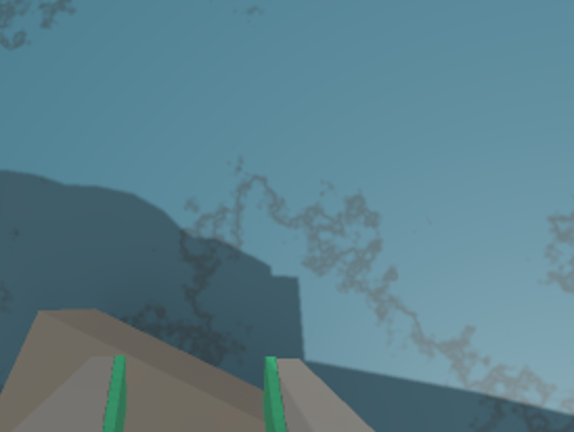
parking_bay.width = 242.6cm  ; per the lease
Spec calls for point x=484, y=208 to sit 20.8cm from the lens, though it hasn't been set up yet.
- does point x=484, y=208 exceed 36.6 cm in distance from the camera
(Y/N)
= N
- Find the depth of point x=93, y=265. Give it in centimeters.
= 24.6
